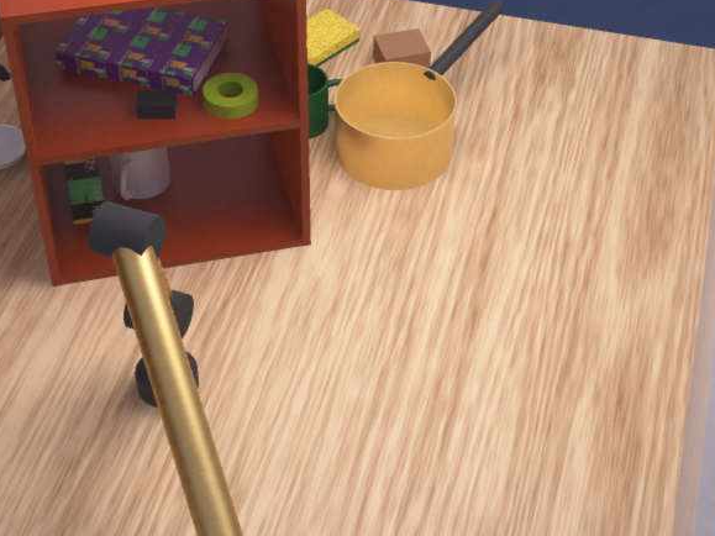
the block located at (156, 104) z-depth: 6 ft
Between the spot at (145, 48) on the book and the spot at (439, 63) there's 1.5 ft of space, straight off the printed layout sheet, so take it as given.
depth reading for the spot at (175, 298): 5.7 ft
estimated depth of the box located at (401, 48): 7.5 ft
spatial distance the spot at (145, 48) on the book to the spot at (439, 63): 1.5 ft
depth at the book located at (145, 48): 6.4 ft
